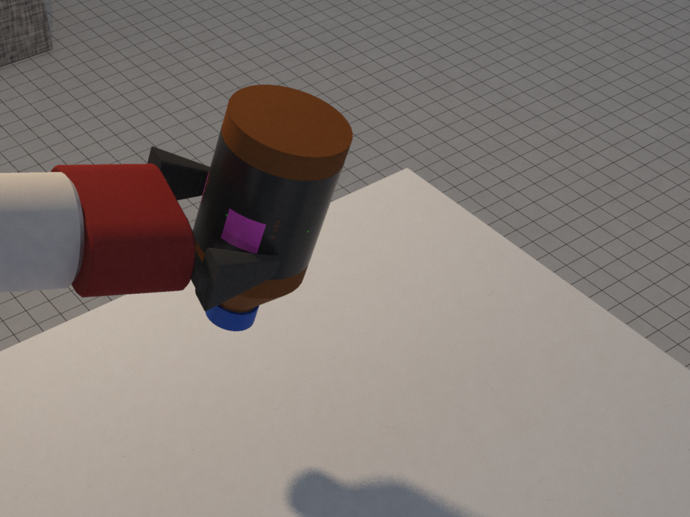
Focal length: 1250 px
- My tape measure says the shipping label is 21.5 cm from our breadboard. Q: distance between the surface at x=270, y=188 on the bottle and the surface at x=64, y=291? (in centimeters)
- ~175.9 cm
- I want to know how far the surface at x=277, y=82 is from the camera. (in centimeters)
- ~291.3 cm
